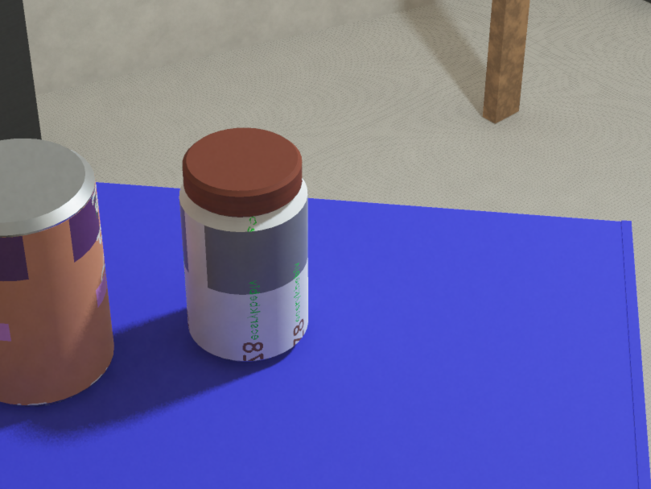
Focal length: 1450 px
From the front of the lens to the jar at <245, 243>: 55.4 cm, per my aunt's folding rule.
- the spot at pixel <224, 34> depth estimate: 305.9 cm
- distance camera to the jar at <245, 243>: 55.4 cm
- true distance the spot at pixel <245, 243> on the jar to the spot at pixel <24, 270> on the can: 8.3 cm
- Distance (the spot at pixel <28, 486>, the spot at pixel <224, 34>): 257.4 cm
